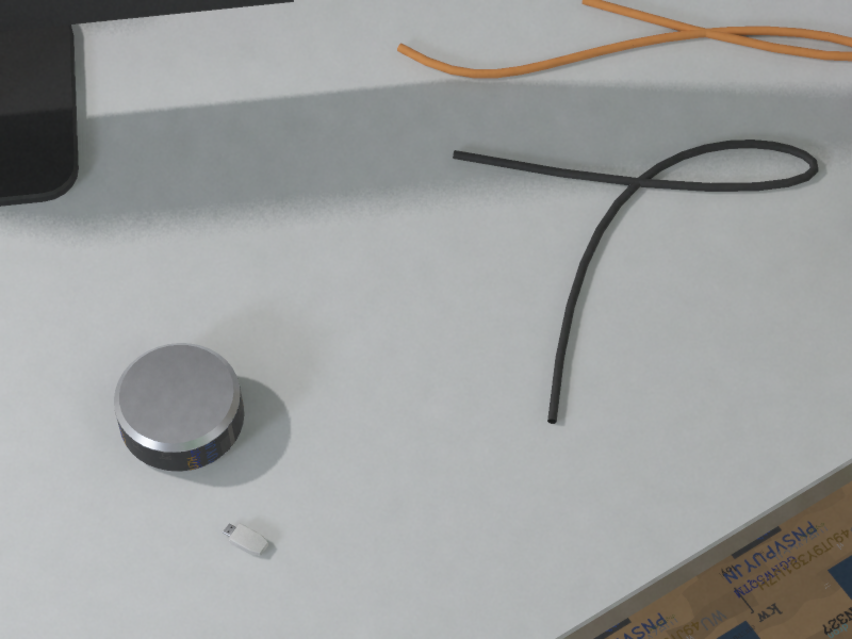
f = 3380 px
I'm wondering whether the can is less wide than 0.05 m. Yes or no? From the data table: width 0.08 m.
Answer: no
